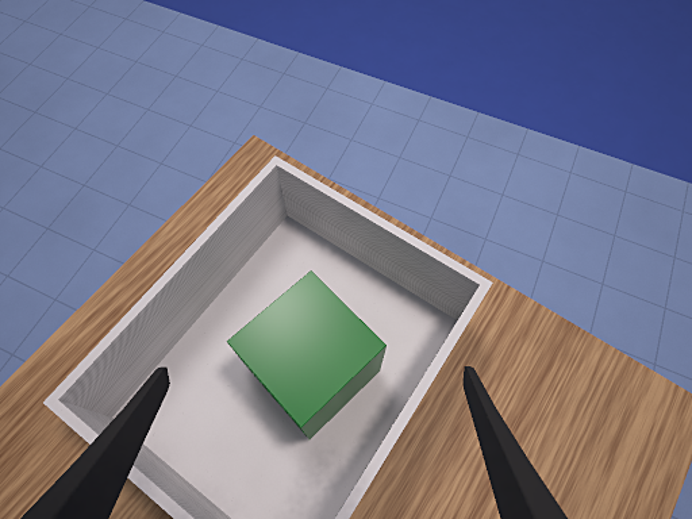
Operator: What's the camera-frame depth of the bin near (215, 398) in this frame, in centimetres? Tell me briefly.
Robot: About 27.9 cm from the camera.
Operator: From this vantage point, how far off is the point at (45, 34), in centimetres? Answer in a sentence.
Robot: It's roughly 41.9 cm from the lens.
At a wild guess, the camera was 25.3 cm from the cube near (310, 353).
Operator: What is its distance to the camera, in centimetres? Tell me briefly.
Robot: About 23.3 cm.
